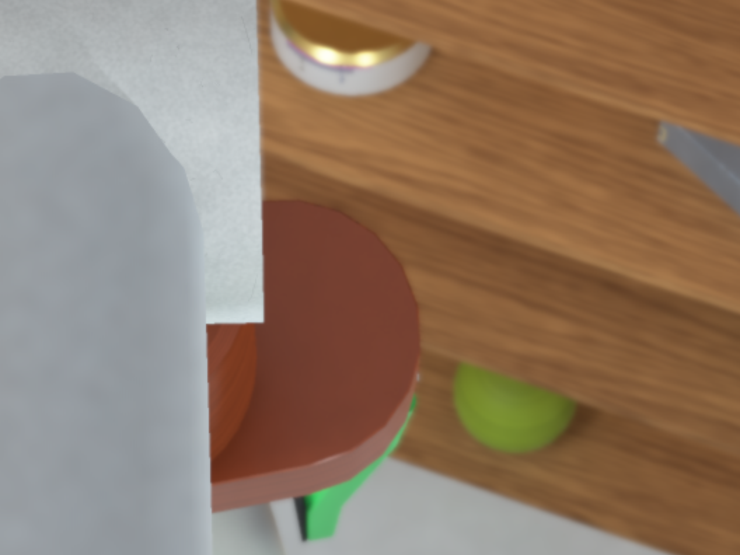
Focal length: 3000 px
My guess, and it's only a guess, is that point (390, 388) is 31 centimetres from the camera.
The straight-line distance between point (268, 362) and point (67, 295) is 21.1 centimetres.
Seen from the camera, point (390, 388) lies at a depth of 61.9 centimetres.
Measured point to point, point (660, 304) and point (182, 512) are 127.8 centimetres apart.
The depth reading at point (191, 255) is 44.7 centimetres.
